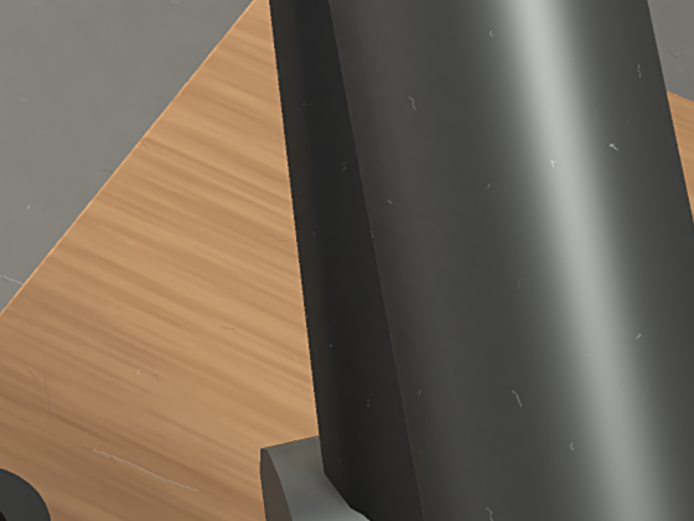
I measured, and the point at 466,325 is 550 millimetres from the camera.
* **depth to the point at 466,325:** 550 millimetres
